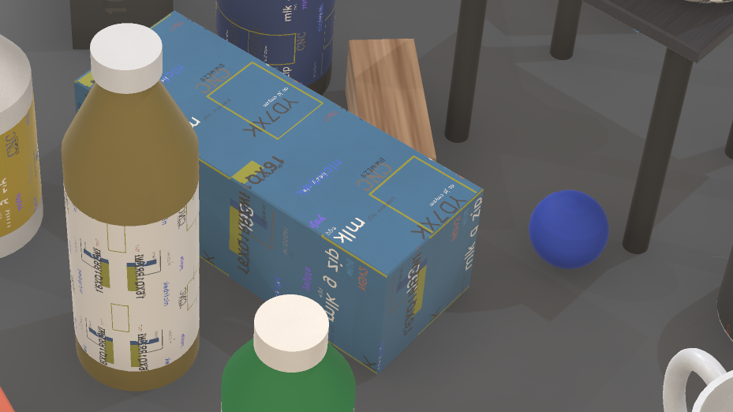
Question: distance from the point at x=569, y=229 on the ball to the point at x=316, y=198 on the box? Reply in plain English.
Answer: Straight-line distance, the point at x=569, y=229 on the ball to the point at x=316, y=198 on the box: 13.3 centimeters.

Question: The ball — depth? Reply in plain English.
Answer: Relative to the camera, the ball sits at a depth of 90.1 centimeters.

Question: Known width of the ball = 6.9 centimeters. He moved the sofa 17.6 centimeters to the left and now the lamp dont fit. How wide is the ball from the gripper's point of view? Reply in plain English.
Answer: Edge to edge, the ball spans 6.9 centimeters.

